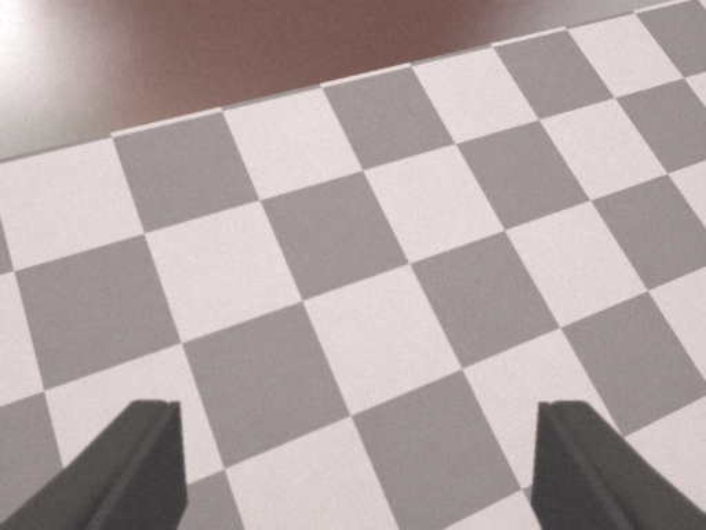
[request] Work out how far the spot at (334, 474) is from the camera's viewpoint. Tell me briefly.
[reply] Roughly 161 millimeters from the viewpoint.
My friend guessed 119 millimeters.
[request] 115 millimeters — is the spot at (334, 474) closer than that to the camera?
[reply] No
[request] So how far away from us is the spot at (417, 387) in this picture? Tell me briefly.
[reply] Close to 175 millimeters.
